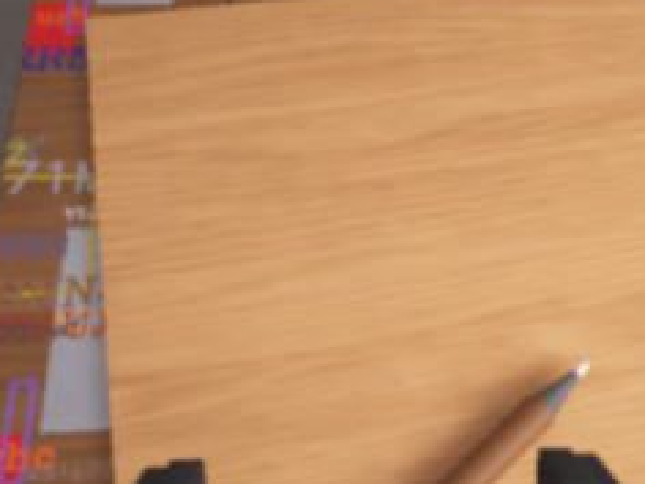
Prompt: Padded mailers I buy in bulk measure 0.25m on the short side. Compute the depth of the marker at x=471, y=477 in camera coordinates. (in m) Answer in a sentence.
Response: It's roughly 0.182 meters from the lens.

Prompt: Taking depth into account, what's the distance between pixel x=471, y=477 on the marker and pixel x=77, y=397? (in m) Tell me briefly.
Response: Straight line: 0.126 meters.

